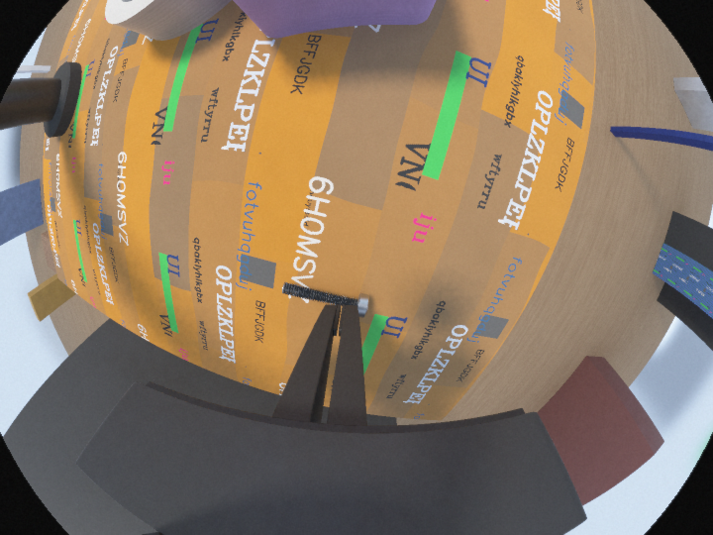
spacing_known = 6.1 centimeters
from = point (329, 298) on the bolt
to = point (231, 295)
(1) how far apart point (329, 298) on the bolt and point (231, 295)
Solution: 6.1 centimeters
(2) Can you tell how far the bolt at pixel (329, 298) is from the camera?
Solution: About 11.8 centimeters
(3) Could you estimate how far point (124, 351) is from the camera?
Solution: About 23 centimeters
